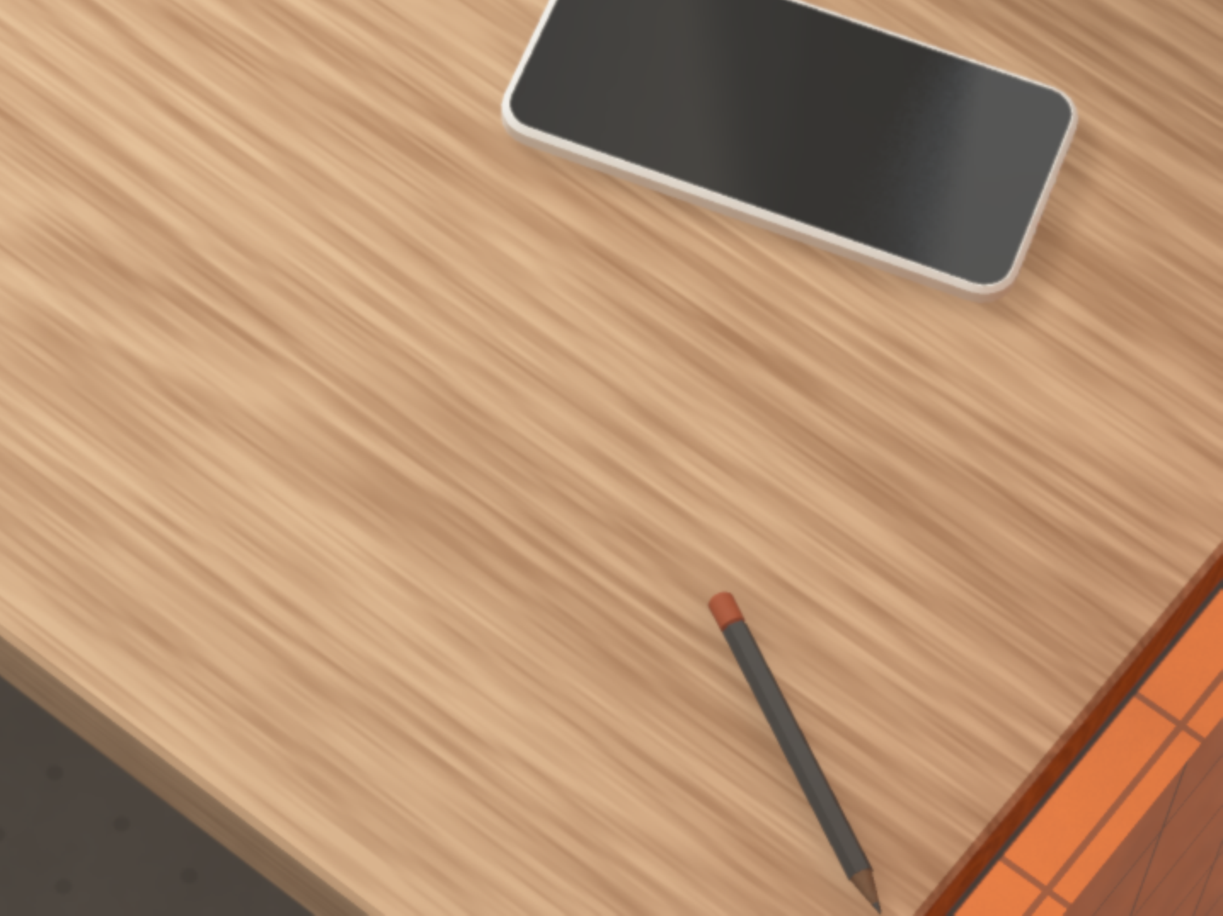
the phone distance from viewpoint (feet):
4.7
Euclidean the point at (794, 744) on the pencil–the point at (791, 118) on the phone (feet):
0.7
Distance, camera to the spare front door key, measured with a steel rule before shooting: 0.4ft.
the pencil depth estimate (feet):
4.3
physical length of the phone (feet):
0.5
